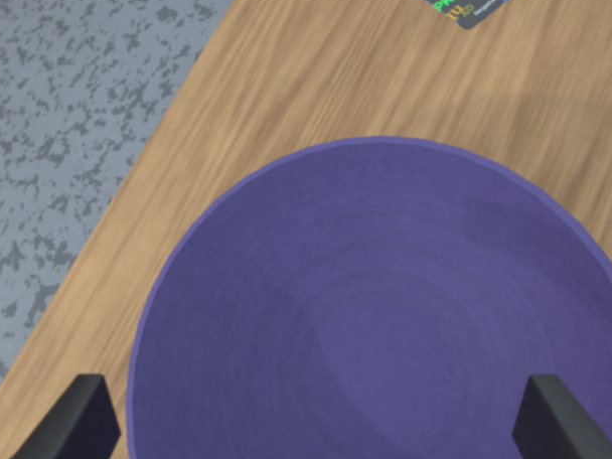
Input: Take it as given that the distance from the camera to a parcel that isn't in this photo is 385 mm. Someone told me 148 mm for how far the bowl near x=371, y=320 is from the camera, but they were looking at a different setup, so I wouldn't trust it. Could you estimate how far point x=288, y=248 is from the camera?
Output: 209 mm
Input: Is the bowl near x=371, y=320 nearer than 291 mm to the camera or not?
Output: Yes
